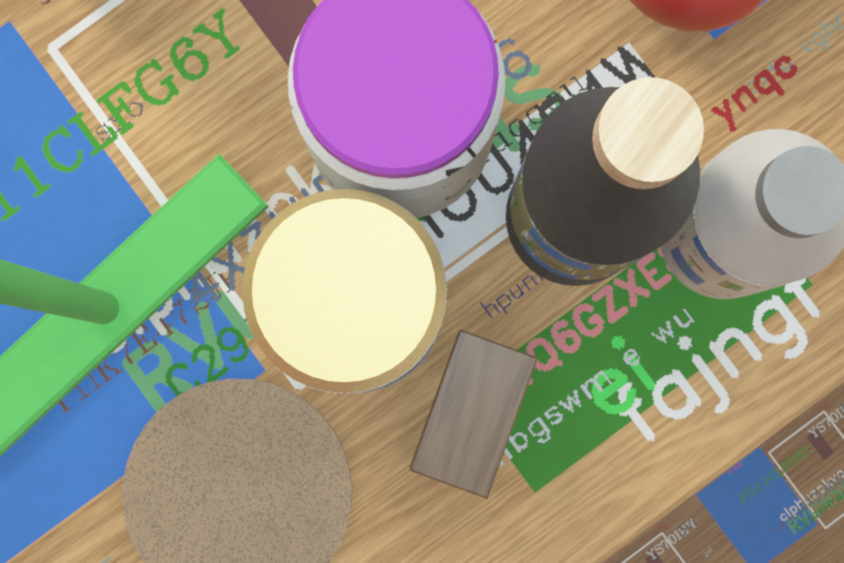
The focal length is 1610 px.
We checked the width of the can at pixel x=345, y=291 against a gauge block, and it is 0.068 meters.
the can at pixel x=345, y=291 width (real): 0.068 meters
